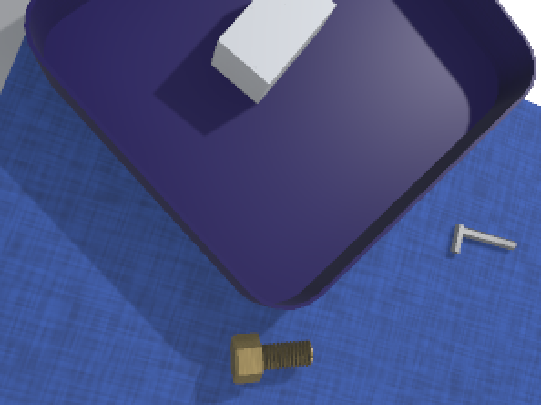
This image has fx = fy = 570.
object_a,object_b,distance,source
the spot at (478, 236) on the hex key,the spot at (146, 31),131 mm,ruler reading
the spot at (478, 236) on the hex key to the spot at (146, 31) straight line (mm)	131
